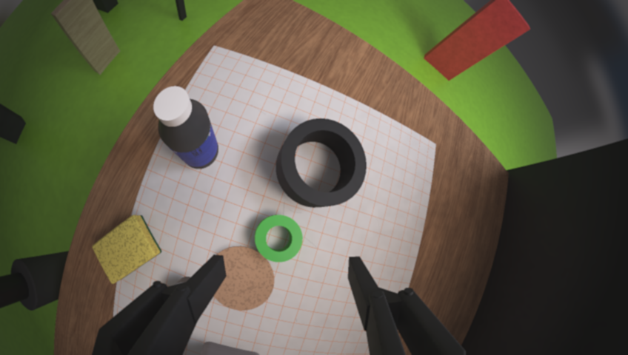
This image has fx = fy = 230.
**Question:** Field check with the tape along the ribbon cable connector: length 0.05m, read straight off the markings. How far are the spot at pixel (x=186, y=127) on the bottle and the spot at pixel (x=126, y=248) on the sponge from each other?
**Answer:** 0.177m

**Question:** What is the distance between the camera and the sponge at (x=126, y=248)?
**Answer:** 0.202m

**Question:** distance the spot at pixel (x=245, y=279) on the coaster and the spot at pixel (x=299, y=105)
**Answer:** 0.25m

